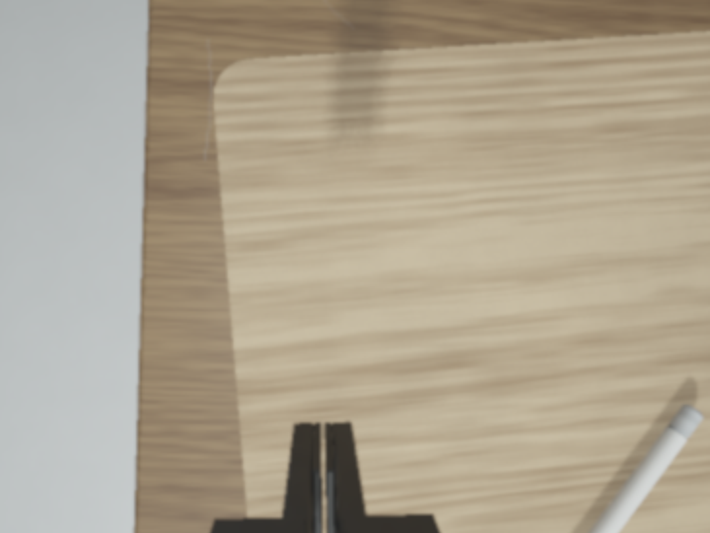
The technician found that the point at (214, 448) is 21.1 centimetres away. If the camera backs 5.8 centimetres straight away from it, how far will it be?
26.9 centimetres.
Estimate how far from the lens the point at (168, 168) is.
20.5 centimetres.
